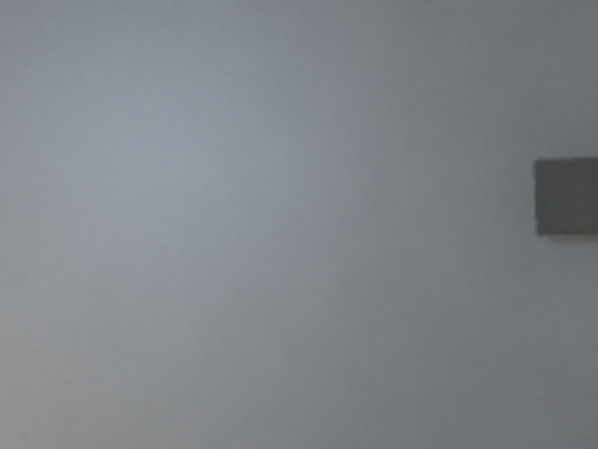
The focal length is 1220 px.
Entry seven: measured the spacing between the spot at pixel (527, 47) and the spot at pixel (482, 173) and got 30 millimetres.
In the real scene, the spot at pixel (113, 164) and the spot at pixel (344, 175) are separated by 52 millimetres, point to point.
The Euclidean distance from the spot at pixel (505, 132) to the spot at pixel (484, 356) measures 50 millimetres.
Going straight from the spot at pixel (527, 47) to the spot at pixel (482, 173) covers 30 millimetres.
